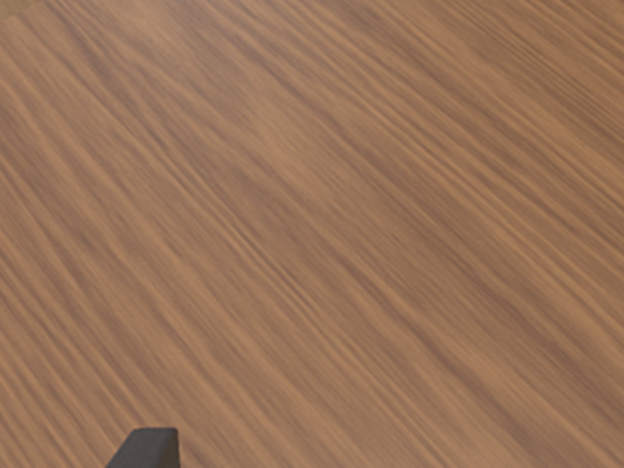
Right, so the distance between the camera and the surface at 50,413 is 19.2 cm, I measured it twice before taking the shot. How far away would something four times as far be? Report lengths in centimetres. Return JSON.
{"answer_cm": 76.8}
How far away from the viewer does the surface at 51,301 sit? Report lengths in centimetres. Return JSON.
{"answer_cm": 20.6}
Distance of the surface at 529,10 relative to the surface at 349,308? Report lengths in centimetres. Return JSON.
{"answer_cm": 9}
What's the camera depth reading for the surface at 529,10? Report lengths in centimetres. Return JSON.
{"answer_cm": 24.1}
